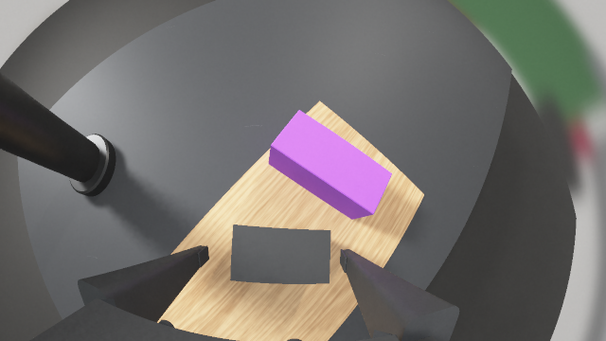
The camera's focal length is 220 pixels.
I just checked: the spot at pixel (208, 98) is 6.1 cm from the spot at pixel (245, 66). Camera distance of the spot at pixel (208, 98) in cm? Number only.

21.7

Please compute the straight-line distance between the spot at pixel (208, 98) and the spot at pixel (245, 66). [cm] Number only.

6.1

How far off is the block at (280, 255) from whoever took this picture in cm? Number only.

13.7

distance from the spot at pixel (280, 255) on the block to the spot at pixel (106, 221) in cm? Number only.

18.7

